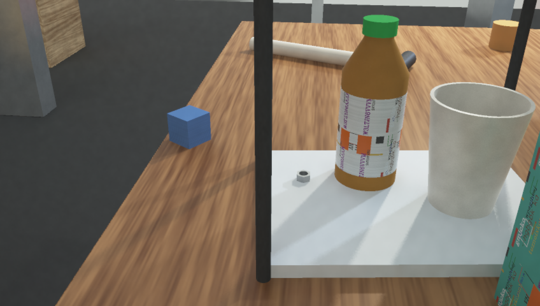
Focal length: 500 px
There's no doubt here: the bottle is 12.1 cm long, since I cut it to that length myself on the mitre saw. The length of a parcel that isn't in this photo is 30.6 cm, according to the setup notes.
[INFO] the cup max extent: 9 cm
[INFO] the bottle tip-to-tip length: 12.1 cm
